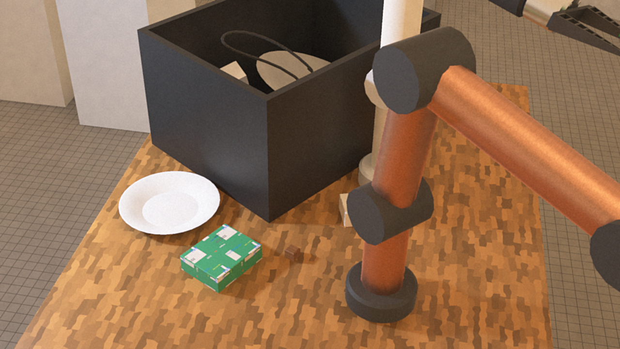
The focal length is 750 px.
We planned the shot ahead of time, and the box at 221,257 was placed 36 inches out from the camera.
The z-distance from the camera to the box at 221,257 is 36 inches.
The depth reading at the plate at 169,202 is 40.5 inches.
